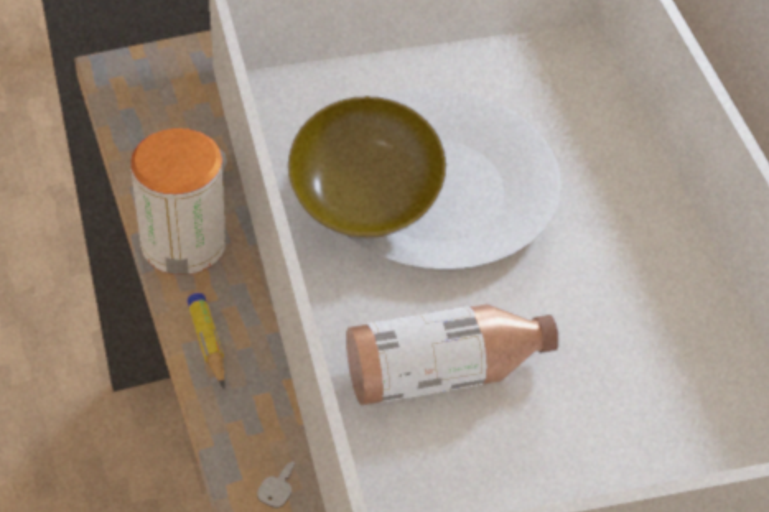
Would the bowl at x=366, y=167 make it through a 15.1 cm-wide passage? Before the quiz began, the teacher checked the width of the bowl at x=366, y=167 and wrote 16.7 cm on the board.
No.
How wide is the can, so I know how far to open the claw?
8.9 cm.
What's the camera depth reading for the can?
134 cm.
